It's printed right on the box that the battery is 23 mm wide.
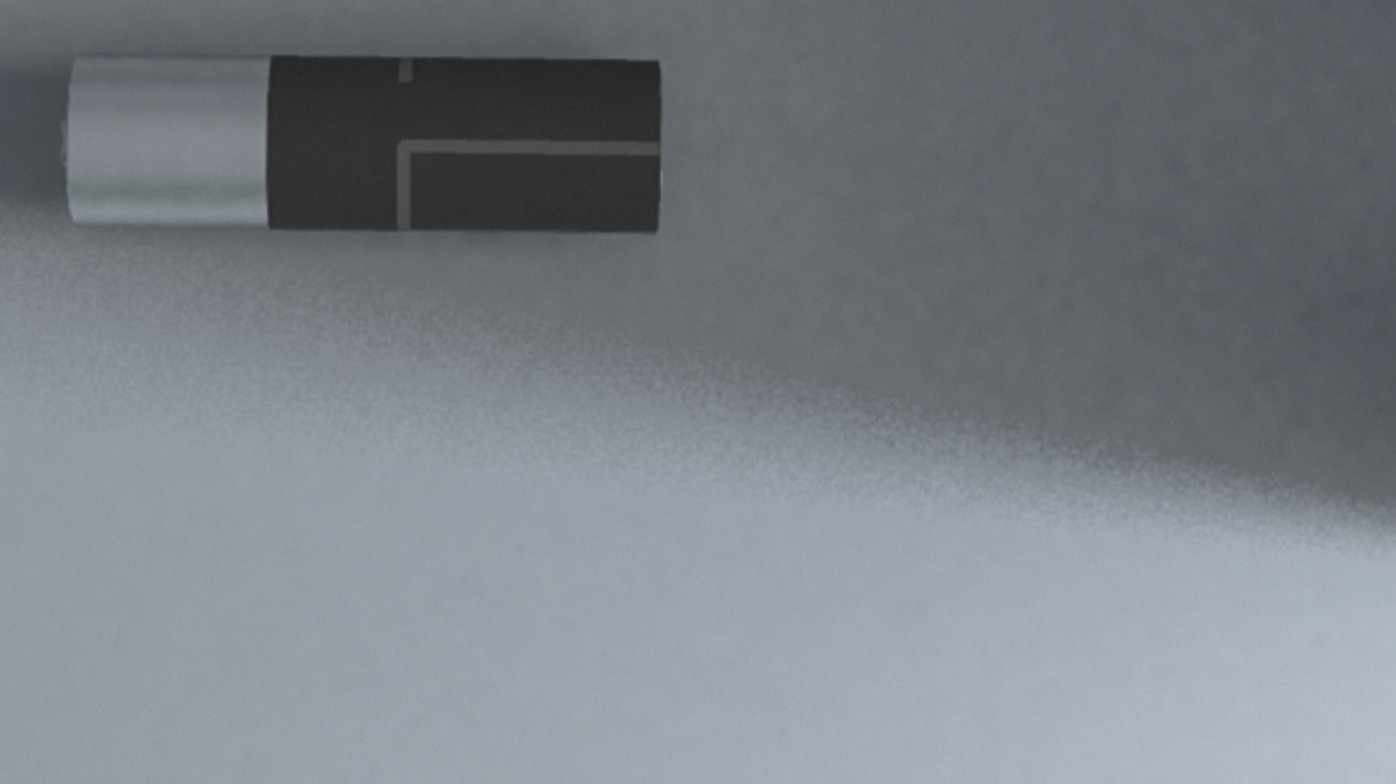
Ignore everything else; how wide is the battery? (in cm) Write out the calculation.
Actual size = 2.3 cm (as stated)
Answer: 2.3 cm
